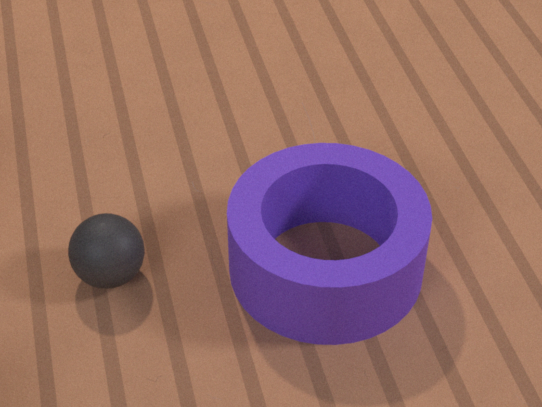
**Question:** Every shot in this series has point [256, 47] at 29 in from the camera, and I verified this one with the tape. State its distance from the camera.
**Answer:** 29 in

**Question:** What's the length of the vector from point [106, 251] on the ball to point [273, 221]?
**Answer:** 4.1 in

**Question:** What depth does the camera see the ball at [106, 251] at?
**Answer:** 21.1 in

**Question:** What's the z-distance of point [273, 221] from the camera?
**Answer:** 23 in

